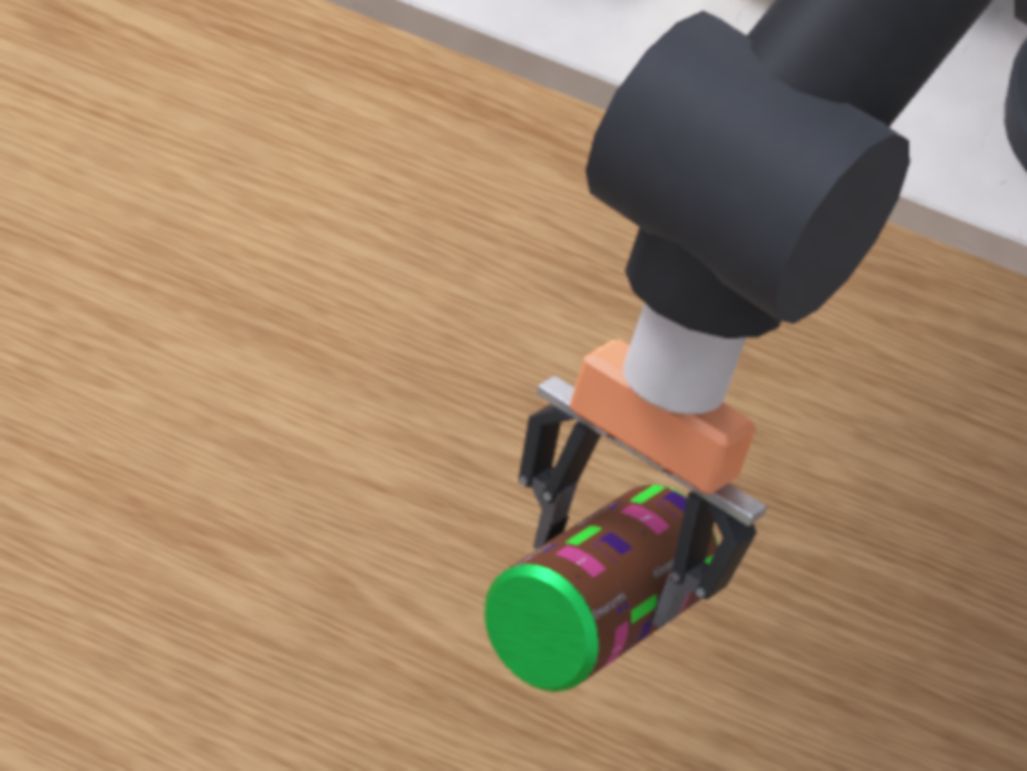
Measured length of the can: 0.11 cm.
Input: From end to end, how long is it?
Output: 0.11 cm can't be right. It looks like about 0.11m.
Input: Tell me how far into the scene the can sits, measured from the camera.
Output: 2.05m
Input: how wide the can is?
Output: 0.06m
